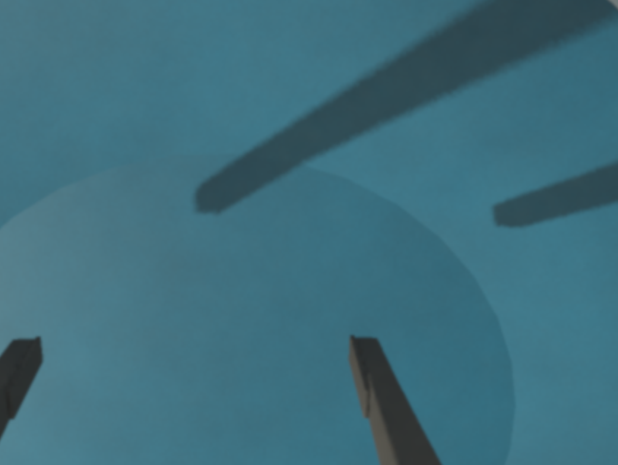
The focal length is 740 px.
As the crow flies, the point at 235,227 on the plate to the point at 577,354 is 8.6 cm.
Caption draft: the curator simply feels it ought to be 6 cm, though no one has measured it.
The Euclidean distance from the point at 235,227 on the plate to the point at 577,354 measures 8.6 cm.
